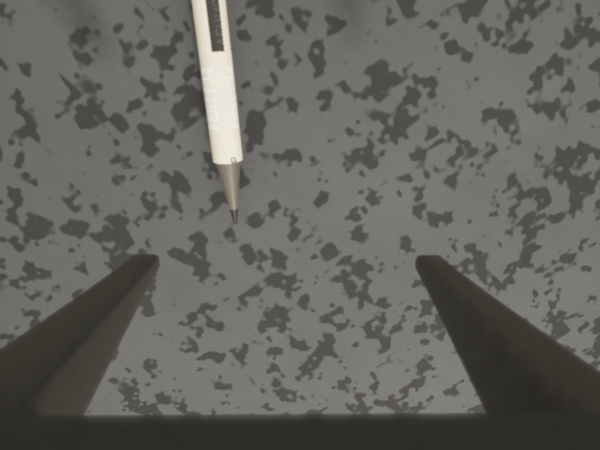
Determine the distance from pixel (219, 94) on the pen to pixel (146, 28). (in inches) 1.2 inches
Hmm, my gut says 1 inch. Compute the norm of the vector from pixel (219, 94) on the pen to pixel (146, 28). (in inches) 1.2 inches
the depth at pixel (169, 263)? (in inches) 6.3 inches
